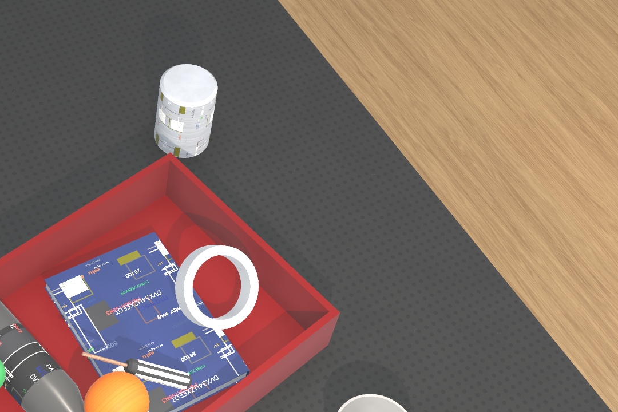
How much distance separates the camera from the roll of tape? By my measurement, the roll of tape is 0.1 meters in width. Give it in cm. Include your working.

Actual size: about 10.0 cm, as given
Edges: (176, 282), (258, 291)
Apparent size = sqrt((258 - 176)^2 + (291 - 282)^2) = 82 px
Focal length: about 1180 px
Distance from the camera = focal length * actual size / apparent size = 1180 * 10.0 / 82 = 143.9 cm
